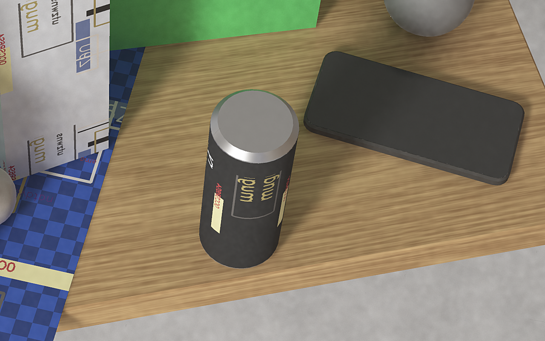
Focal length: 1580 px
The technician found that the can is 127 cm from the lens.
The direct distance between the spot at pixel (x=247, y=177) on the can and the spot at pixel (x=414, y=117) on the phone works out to 28 cm.
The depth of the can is 127 cm.
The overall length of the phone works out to 20 cm.
